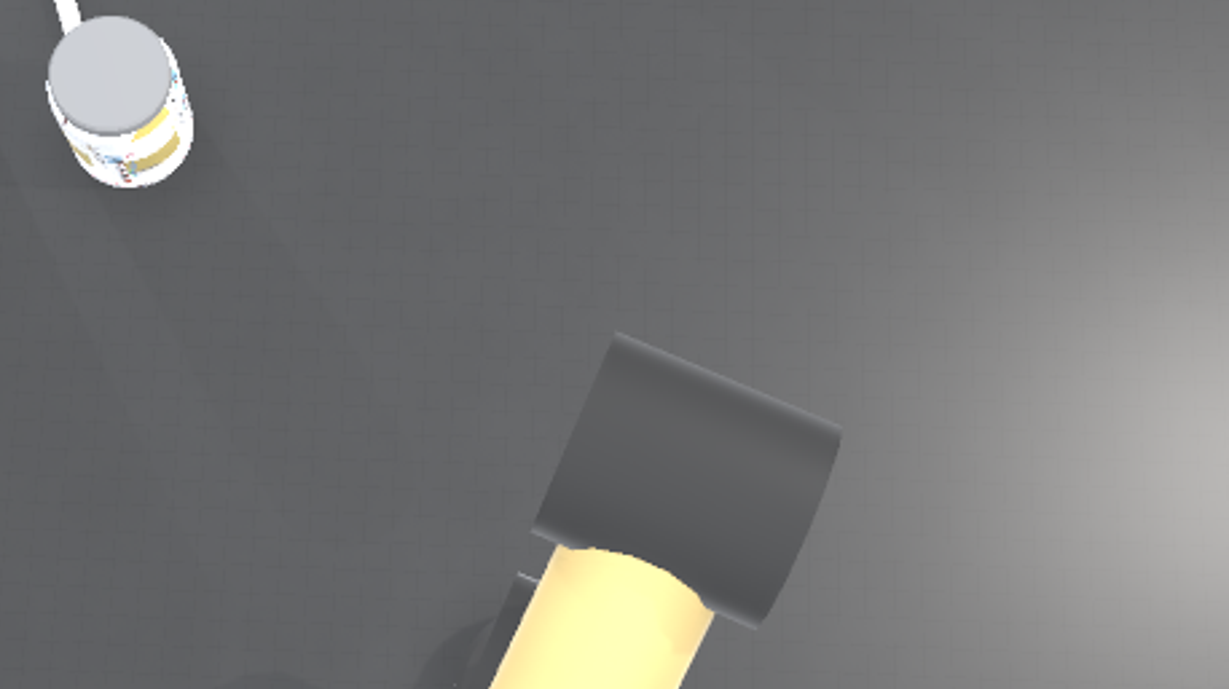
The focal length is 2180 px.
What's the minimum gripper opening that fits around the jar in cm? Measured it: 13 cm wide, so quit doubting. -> 13 centimeters.
